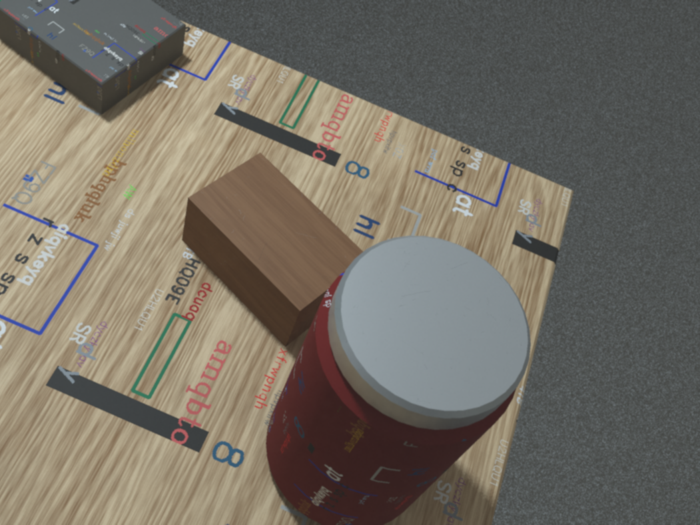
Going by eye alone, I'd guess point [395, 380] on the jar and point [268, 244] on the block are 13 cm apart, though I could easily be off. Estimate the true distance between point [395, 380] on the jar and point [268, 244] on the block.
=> approximately 16.2 cm
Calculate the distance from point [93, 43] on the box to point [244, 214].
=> approximately 15.2 cm
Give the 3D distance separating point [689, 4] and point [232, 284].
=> approximately 209.5 cm
